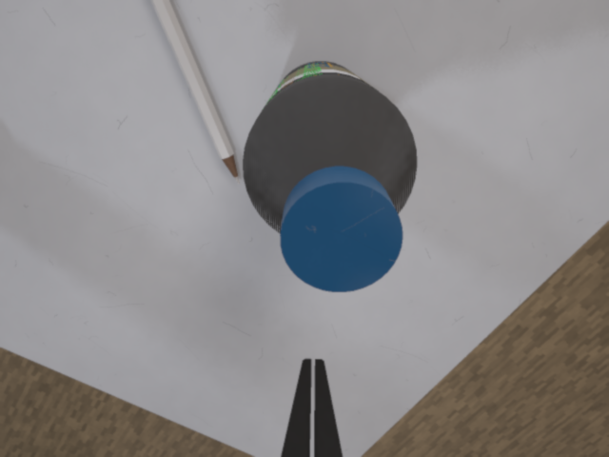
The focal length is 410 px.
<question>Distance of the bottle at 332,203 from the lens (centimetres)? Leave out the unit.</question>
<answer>10</answer>
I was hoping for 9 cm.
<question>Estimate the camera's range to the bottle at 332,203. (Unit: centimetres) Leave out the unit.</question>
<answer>10</answer>
